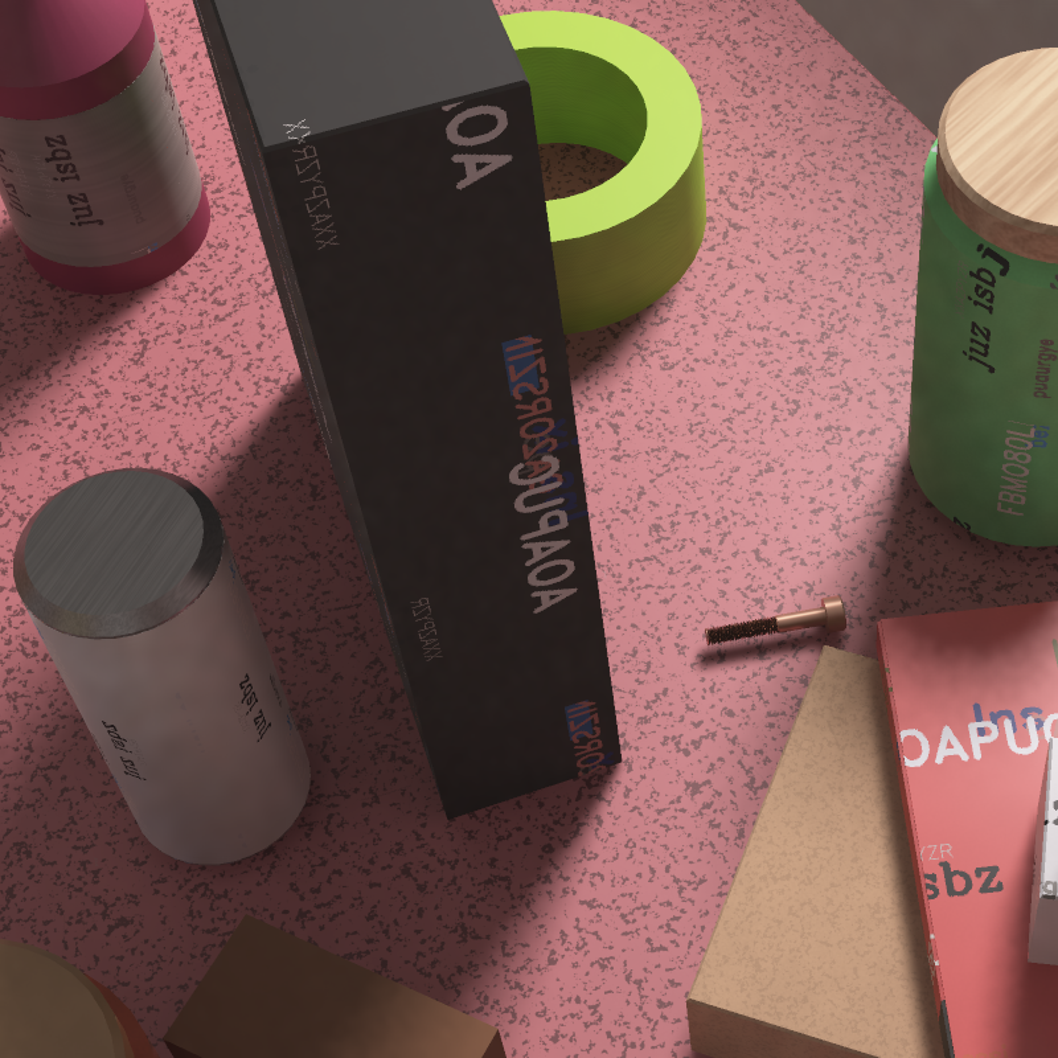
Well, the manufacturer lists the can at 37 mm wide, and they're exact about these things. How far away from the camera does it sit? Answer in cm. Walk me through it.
True span = 3.7 cm (your figure)
Endpoints: (80, 710), (257, 622)
Span in the image = √((257 − 80)² + (710 − 622)²) = 198 px
Focal length ≈ 2240 px
Depth = focal length × true span ÷ span in the image = 2240 × 3.7 ÷ 198 = 41.9 cm
